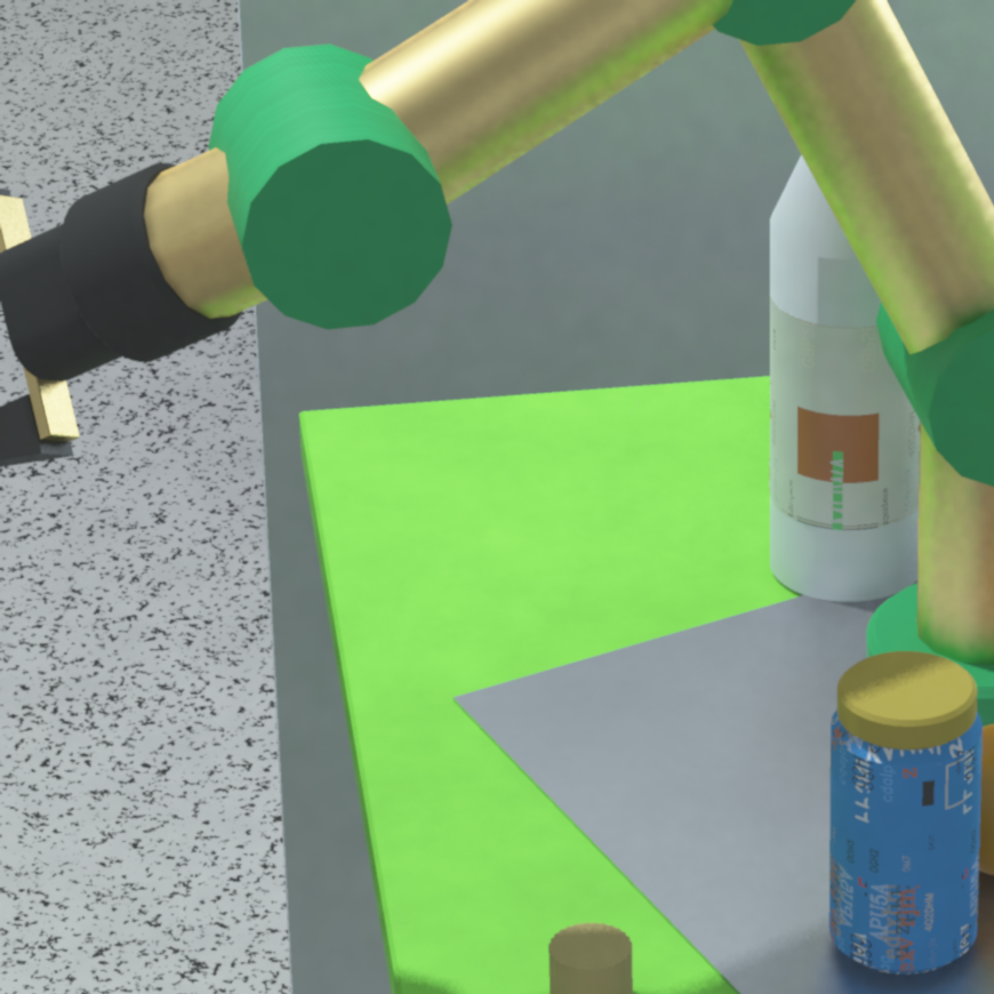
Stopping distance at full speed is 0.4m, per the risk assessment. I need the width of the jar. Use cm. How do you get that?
Depth ≈ 225.5 cm
Edges: (829, 811), (979, 813)
Apparent size = √((979 − 829)² + (813 − 811)²) = 150 px
Focal length ≈ 5290 px
True size = depth × apparent size ÷ focal length = 225.5 × 150 ÷ 5290 = 6.4 cm
